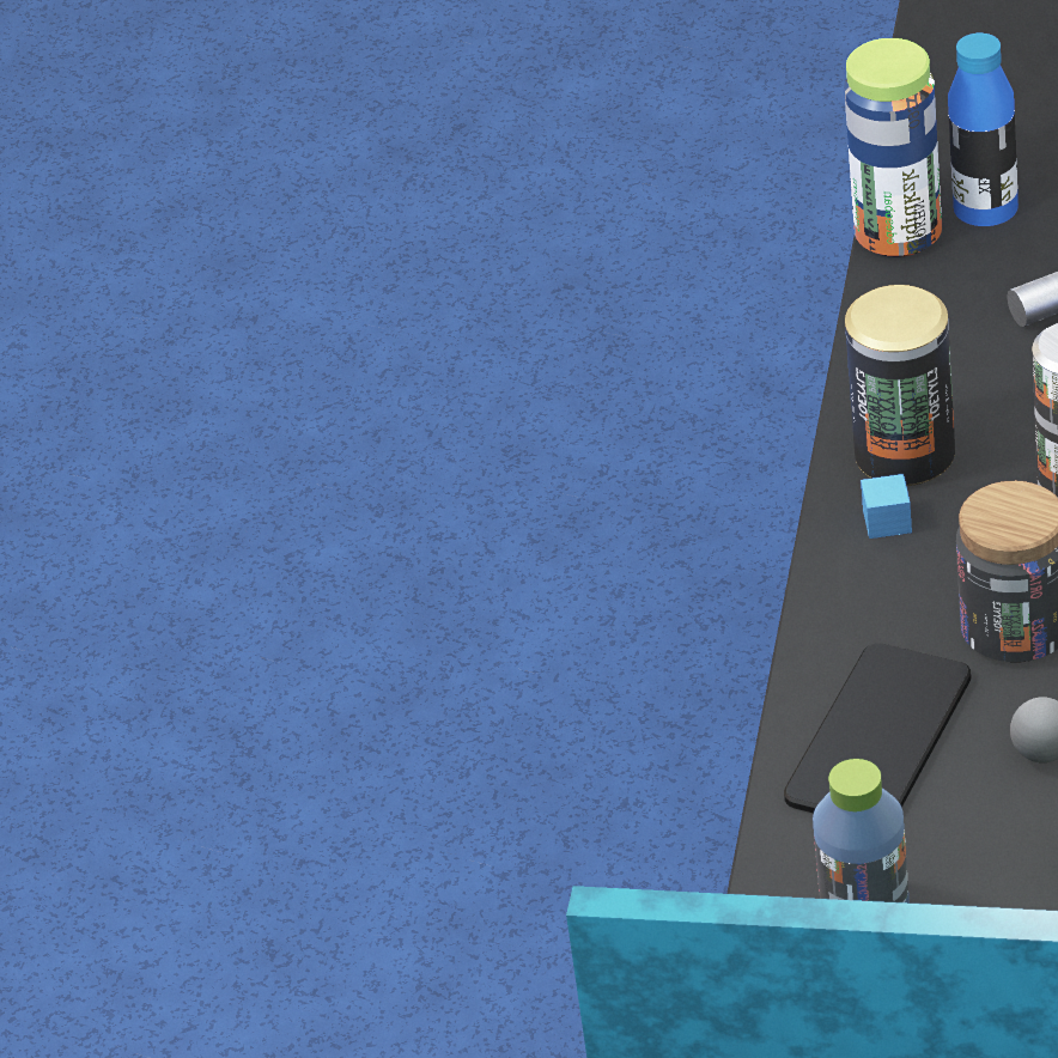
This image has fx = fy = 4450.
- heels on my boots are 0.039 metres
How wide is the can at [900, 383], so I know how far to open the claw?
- Approx. 0.07 metres.
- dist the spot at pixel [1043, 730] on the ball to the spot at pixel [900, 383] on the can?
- Approx. 0.28 metres.
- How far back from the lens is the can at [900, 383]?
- Approx. 2.84 metres.
